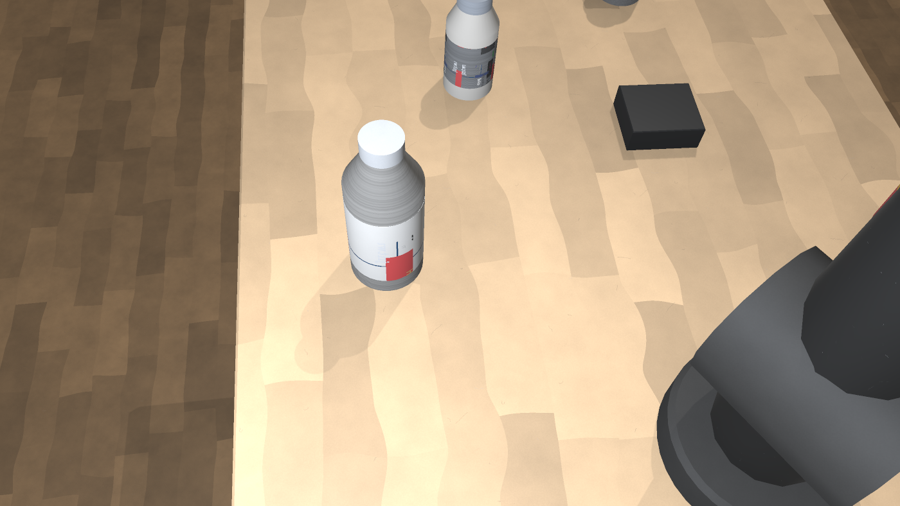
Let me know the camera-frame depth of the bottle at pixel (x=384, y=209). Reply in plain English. I'd estimate 505mm.
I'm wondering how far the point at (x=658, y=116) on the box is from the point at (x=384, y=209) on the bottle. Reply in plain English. Roughly 293mm.
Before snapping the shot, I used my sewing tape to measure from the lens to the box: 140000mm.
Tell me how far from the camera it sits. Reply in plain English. About 670mm, going by the photo. Is 140000mm a typo?
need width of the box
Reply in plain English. Probably around 71mm.
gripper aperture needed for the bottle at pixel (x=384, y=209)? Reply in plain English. Just about 54mm.
